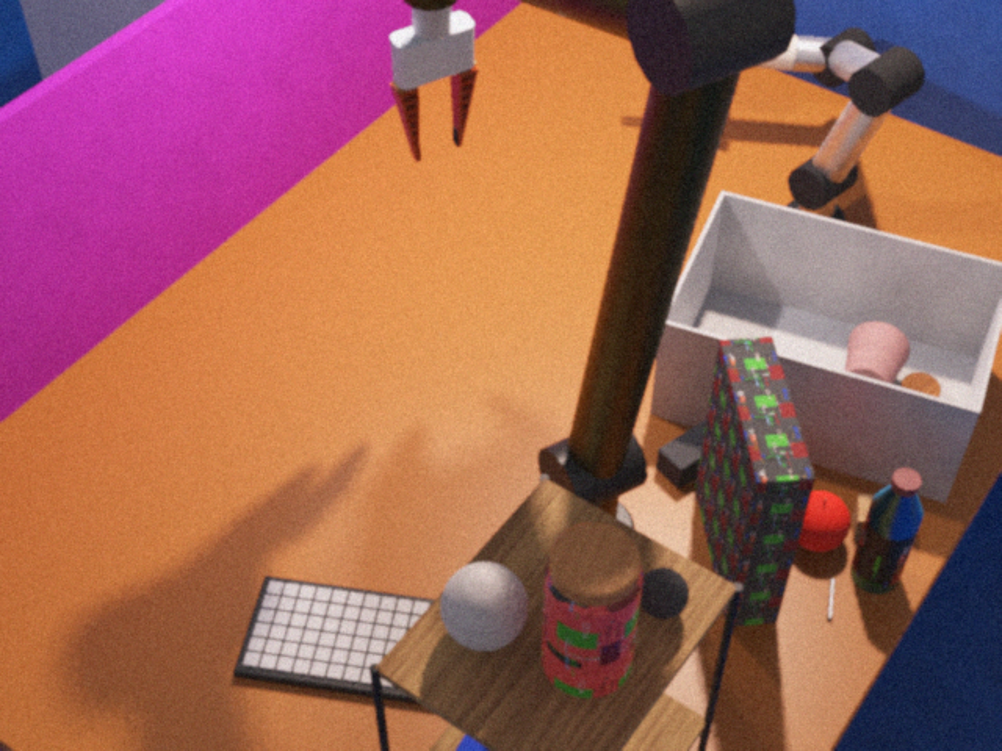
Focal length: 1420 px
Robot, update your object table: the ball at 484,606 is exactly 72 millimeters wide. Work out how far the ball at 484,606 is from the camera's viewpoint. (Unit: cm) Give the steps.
Actual size: about 7.2 cm (as stated)
Edge pixels: (440, 606), (526, 606)
Size in pixels = 526 - 440 = 86 px
Depth = focal length * actual size / size in pixels = 1420 * 7.2 / 86 = 118.9 cm
